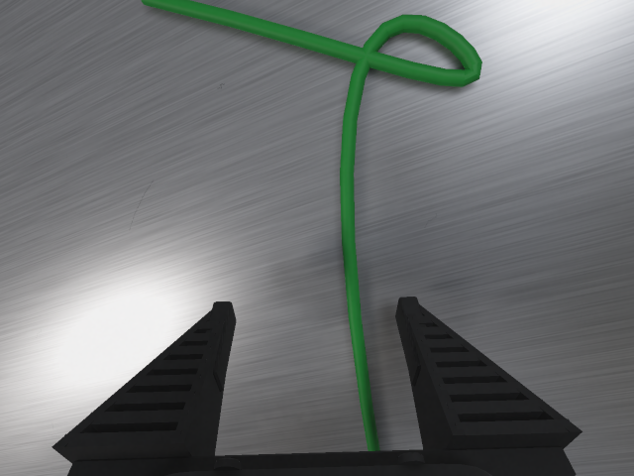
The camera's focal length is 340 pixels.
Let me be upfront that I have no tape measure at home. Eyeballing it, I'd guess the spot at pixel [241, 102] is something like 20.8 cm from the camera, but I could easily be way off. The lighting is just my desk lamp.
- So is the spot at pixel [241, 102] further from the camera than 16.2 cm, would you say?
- No
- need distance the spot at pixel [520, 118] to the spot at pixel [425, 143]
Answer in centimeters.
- 2.8 cm
